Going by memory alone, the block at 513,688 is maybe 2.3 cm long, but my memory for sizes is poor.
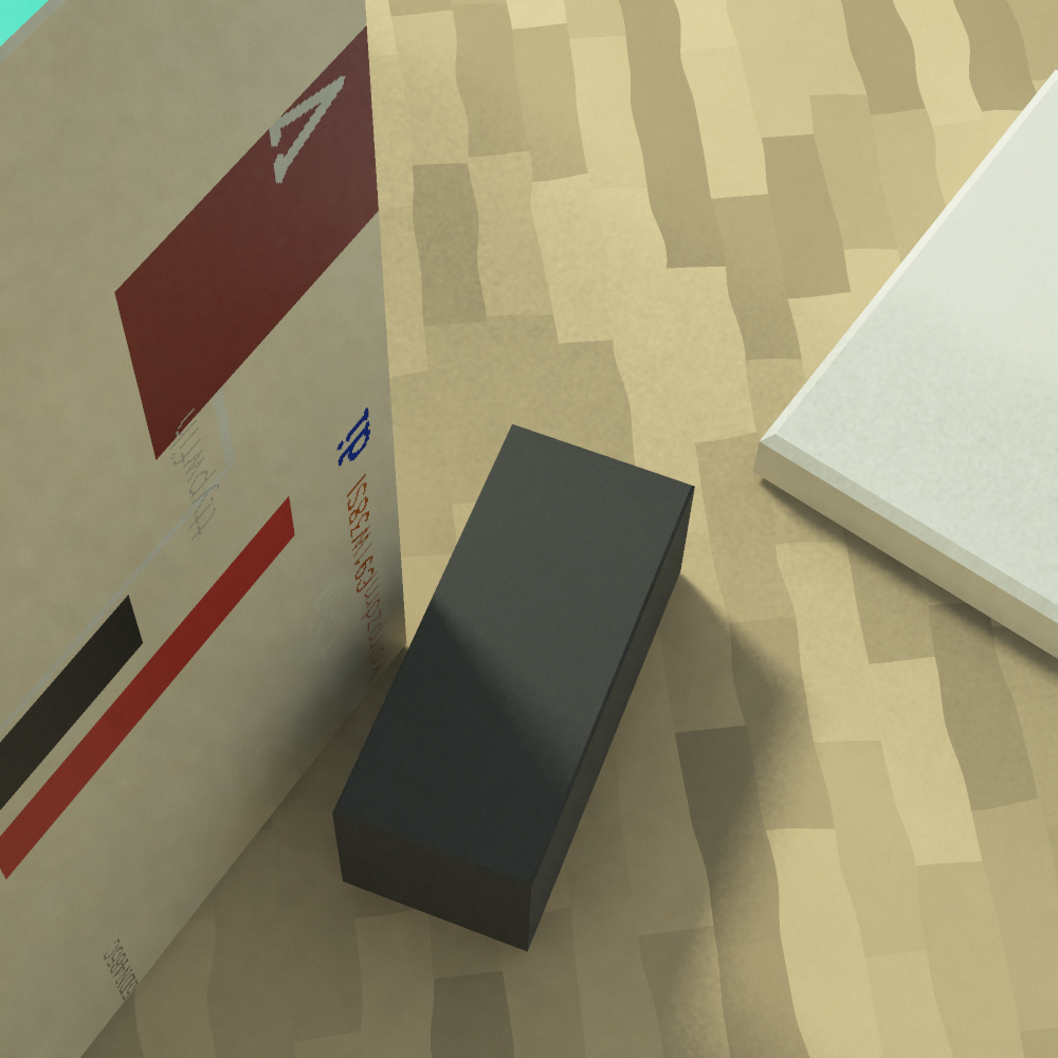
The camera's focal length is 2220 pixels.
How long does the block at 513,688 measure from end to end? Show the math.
Depth ≈ 38.2 cm
Edge pixels: (419, 909), (601, 455)
Apparent span = √((601 − 419)² + (909 − 455)²) = 489 px
Actual span = depth × apparent span / focal length = 38.2 × 489 / 2220 = 8.4 cm
